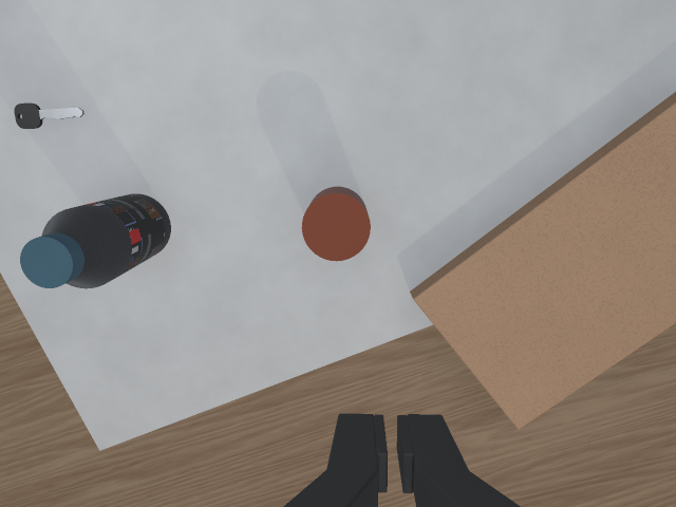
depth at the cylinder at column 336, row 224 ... 36.1 centimeters
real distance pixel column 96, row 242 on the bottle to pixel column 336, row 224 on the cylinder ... 15.4 centimeters
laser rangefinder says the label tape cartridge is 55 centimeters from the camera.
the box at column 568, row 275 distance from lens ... 40 centimeters
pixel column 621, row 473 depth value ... 46.2 centimeters
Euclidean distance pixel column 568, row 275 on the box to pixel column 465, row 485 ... 32.8 centimeters
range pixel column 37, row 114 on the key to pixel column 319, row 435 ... 35 centimeters
